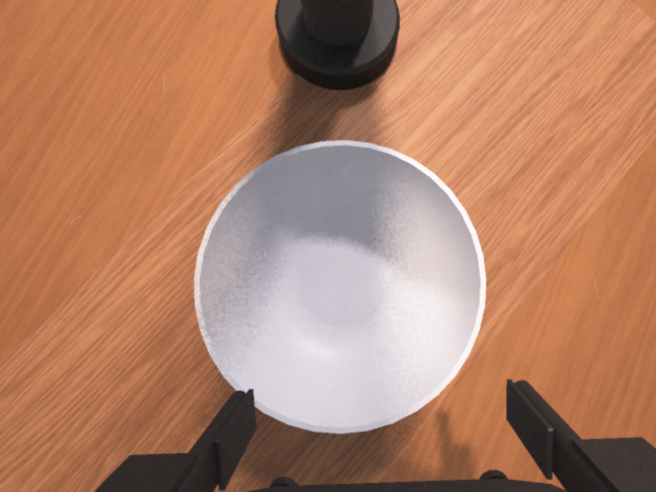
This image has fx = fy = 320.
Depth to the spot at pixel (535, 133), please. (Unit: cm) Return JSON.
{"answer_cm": 22.5}

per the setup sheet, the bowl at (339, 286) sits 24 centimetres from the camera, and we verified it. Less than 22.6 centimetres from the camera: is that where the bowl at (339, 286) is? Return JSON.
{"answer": false}

